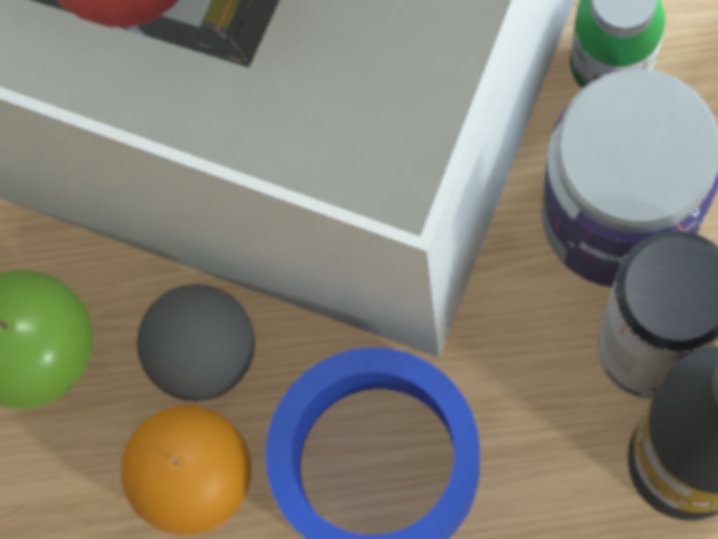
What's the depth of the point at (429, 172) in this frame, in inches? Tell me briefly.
That's 36.5 inches.

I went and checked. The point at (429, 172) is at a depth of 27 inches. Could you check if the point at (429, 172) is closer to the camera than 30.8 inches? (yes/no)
Yes

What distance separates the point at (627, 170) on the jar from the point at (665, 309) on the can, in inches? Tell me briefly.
2 inches

